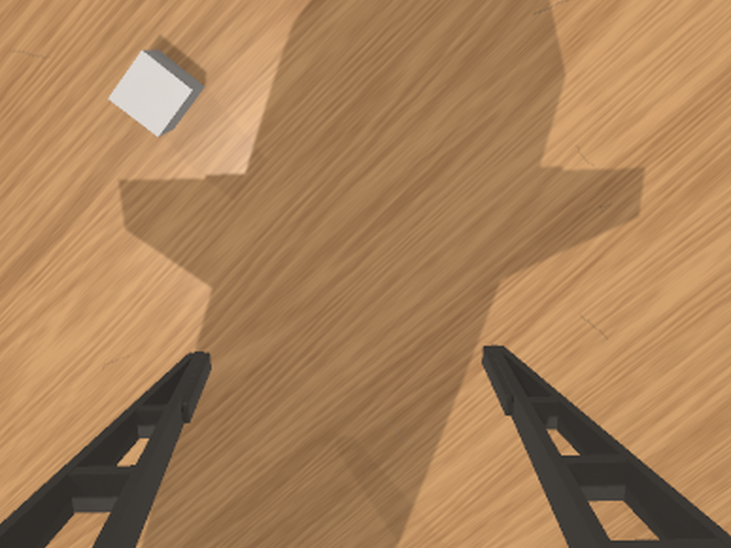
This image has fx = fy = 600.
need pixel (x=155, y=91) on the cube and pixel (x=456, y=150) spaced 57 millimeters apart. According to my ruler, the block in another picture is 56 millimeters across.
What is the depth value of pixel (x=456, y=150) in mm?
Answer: 194 millimeters.
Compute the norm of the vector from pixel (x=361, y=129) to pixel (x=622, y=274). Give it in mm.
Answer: 104 millimeters.
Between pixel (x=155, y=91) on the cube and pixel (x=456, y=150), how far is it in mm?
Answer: 94 millimeters.
